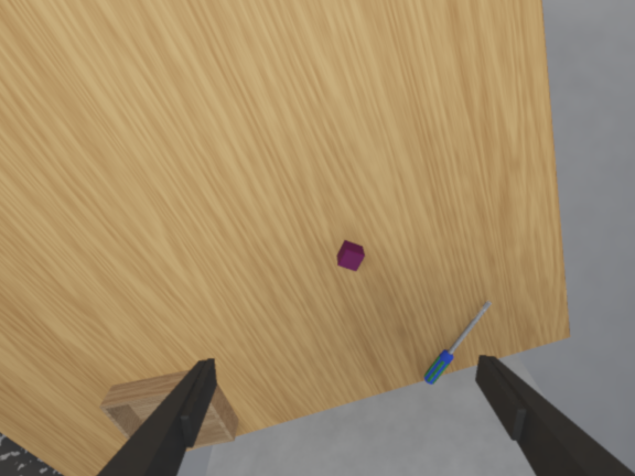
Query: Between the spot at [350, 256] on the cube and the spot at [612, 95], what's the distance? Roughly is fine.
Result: 1.27 m
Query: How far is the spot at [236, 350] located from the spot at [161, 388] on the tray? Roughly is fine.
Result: 0.09 m
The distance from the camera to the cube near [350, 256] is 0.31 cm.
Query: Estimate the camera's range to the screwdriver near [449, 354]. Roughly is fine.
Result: 0.39 m
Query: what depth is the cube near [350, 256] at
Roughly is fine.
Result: Roughly 0.31 m. The 0.31 cm figure must have the wrong number or unit.
